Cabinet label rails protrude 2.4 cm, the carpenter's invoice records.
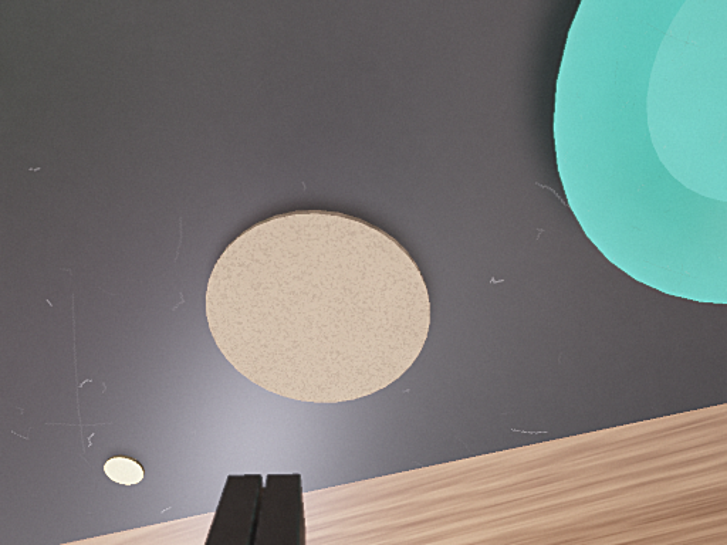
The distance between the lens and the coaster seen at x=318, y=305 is 23.4 cm.
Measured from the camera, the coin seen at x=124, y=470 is 29.1 cm away.
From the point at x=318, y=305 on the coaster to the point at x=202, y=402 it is 8.8 cm.
